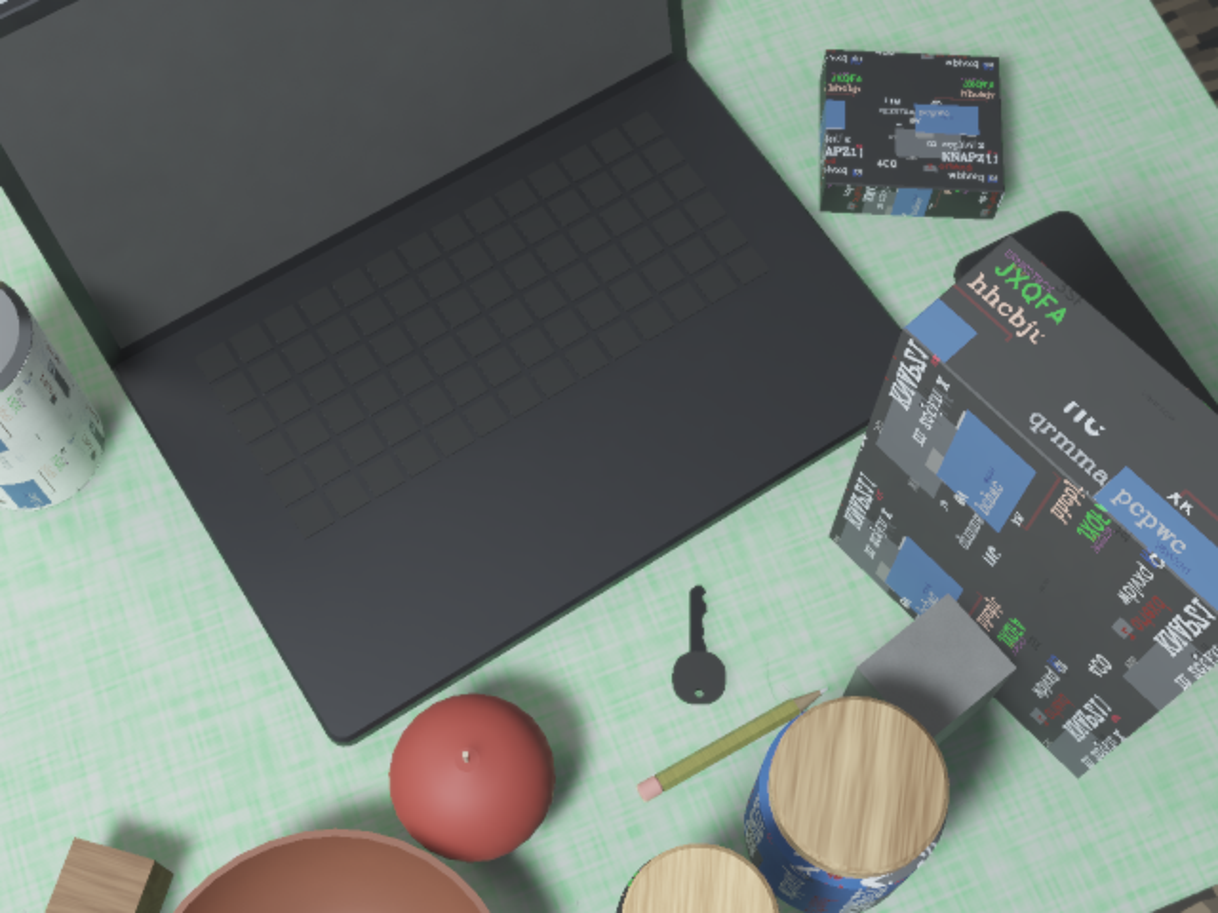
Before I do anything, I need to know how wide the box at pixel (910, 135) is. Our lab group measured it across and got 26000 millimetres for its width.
About 91 millimetres, going by the photo. Is 26000 millimetres a typo?
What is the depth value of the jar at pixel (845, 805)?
659 millimetres
